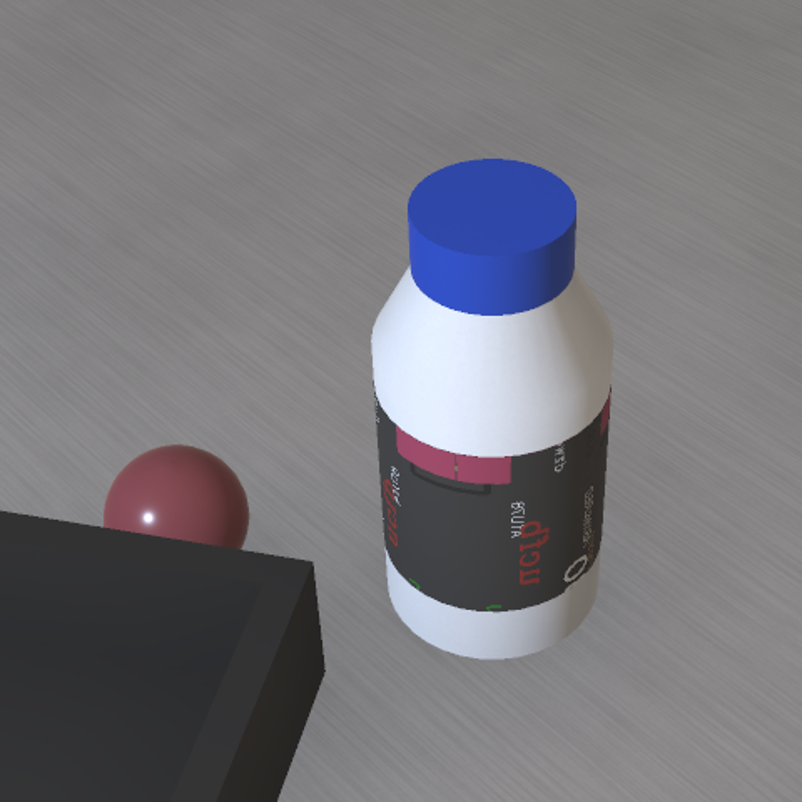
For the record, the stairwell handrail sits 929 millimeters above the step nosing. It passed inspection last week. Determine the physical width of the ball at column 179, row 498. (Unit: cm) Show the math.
Depth ≈ 33.4 cm
Opposite edges: (113, 481), (247, 503)
Size in the image = √((247 − 113)² + (503 − 481)²) = 136 px
Focal length ≈ 1600 px
Actual size = depth × size in the image ÷ focal length = 33.4 × 136 ÷ 1600 = 2.8 cm
